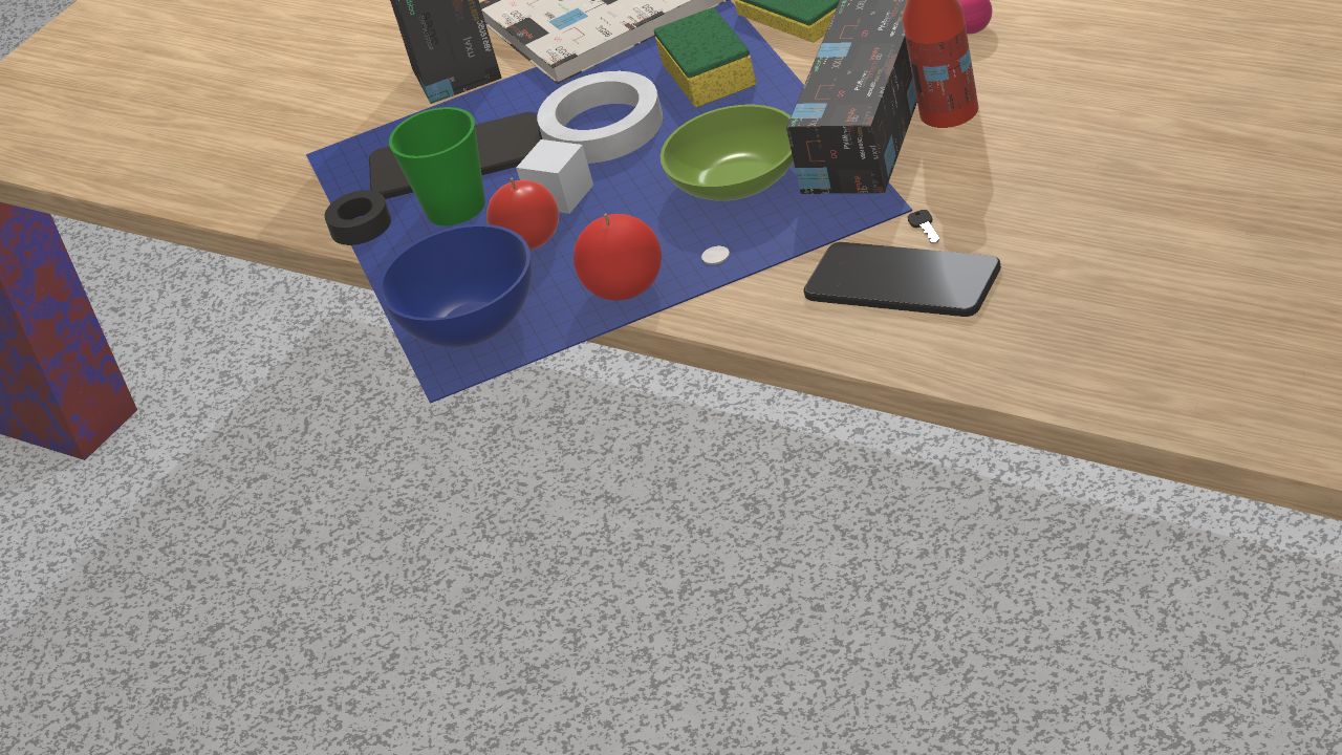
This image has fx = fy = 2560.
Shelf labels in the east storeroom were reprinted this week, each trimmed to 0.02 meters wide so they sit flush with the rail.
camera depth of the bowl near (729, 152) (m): 2.19
